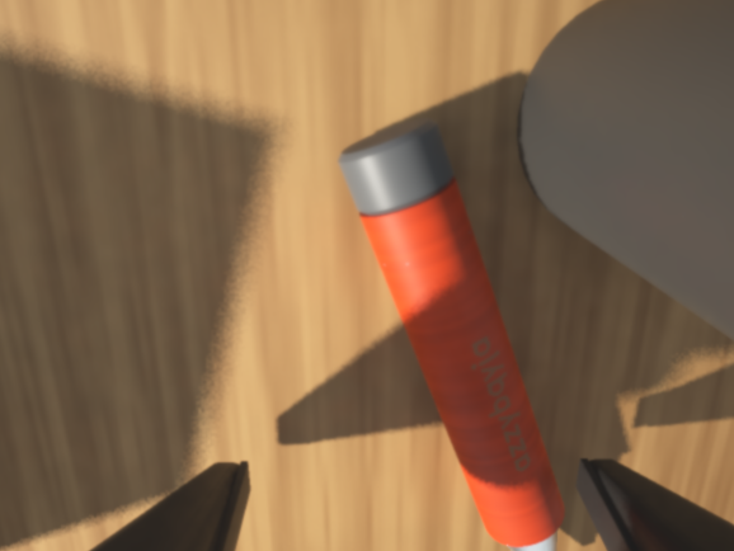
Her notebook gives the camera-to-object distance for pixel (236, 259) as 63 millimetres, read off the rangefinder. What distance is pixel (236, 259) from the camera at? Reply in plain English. 63 millimetres, as you mentioned.
